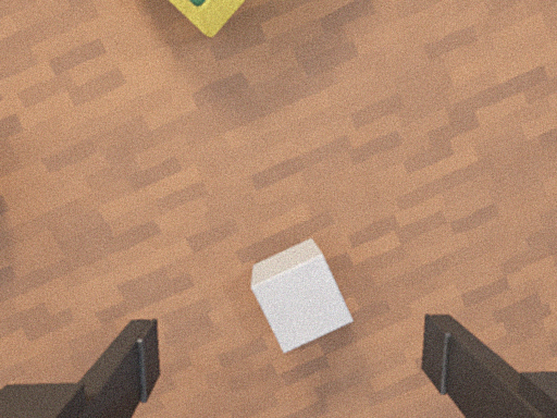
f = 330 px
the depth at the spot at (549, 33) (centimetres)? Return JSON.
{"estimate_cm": 17.7}
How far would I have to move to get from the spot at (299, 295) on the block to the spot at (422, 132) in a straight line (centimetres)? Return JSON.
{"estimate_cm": 11}
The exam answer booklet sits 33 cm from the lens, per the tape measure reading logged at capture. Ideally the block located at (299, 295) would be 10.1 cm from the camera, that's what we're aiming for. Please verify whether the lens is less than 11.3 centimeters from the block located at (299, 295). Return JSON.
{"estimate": false}
